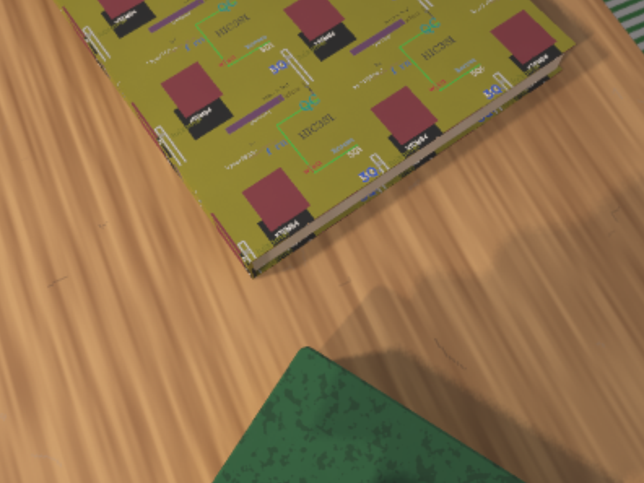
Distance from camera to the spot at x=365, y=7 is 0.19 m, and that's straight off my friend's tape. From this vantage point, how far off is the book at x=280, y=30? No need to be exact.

0.19 m.

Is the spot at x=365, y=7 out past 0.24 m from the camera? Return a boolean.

false

